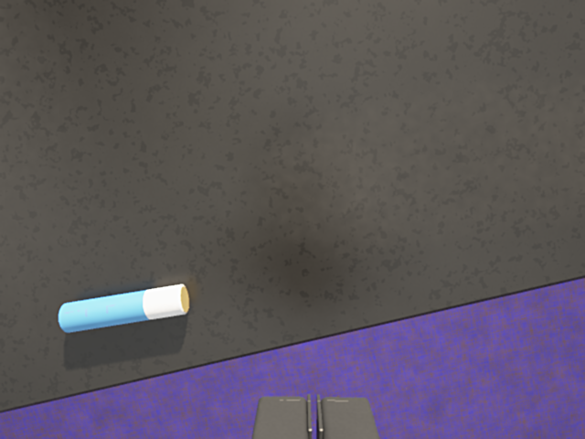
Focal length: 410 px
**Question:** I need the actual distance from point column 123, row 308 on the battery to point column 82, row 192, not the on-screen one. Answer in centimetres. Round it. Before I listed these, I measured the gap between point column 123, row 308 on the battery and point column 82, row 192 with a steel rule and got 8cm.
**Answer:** 8cm.

